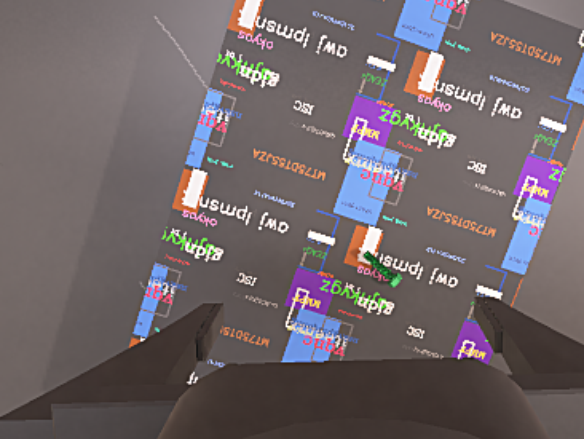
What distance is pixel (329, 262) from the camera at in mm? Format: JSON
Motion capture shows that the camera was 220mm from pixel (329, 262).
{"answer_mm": 220}
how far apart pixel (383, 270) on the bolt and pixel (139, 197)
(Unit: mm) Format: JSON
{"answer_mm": 98}
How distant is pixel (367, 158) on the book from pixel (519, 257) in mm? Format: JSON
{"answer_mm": 66}
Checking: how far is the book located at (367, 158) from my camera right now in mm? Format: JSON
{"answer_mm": 211}
